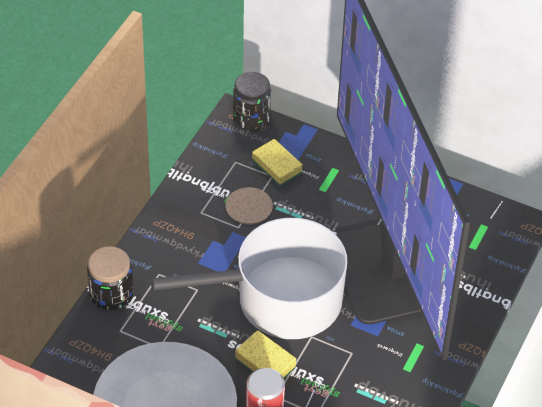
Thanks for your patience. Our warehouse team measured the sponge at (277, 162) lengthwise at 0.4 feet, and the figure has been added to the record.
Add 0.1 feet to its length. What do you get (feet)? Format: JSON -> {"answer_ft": 0.5}
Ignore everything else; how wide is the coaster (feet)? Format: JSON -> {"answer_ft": 0.4}
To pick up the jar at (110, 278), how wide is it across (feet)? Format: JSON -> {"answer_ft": 0.3}
